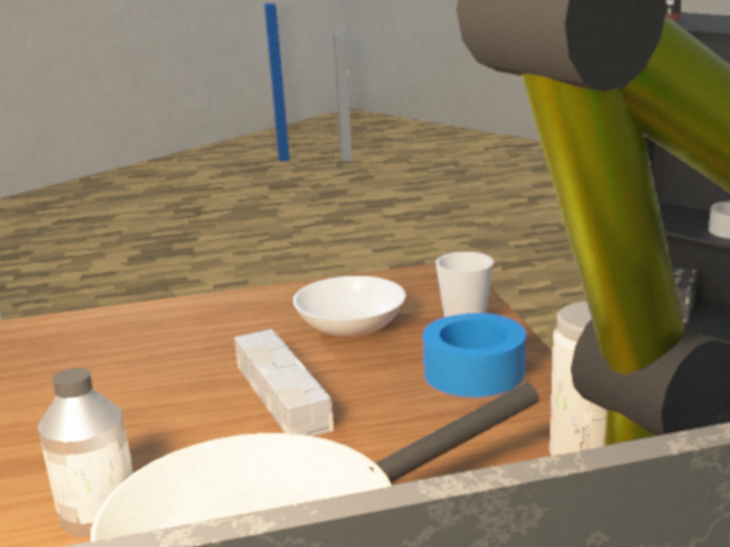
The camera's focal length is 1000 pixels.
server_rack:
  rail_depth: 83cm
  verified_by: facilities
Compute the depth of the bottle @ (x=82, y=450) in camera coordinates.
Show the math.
Real span ≈ 6.5 cm
Opposite edges: (46, 460), (126, 442)
Apparent span = √((126 - 46)² + (460 - 442)²) = 82 px
Depth = focal length · real span / apparent span = 1000 · 6.5 / 82 = 79.3 cm
